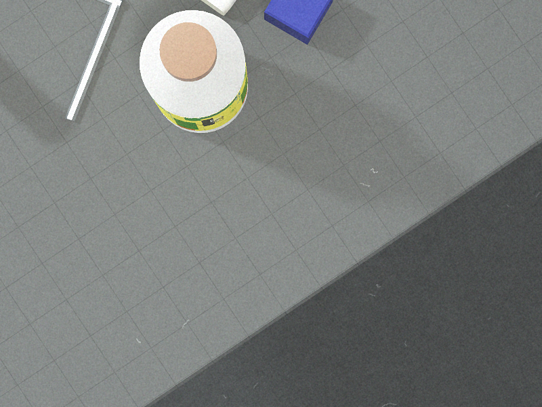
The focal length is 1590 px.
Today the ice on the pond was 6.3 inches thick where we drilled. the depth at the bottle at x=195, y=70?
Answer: 33 inches
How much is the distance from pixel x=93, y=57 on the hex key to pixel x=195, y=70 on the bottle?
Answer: 6.6 inches
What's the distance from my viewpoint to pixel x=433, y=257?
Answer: 67.3 inches
